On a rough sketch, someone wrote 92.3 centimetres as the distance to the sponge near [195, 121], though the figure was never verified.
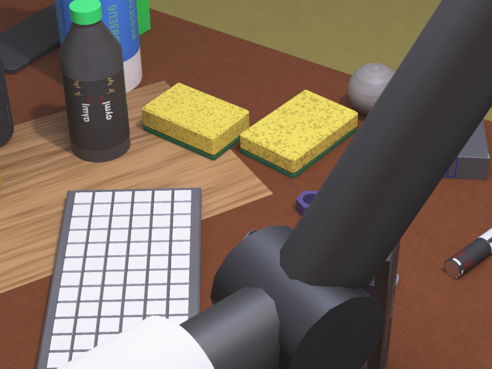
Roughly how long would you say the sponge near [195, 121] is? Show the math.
Distance ~ 111.0 cm
Endpoints: (149, 102), (240, 139)
Size in pixels = sqrt((240 - 149)**2 + (139 - 102)**2) = 98 px
Focal length ~ 1060 px
Actual size = distance * size in pixels / focal length = 111.0 * 98 / 1060 = 10.3 cm
